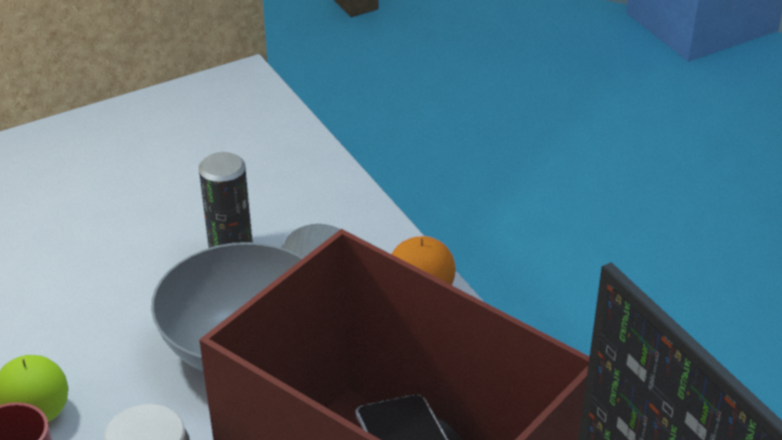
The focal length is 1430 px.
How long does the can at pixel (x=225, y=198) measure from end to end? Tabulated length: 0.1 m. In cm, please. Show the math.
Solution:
Actual size = 10.0 cm (your figure)
There's nothing to calculate: the length is 10.0 cm.
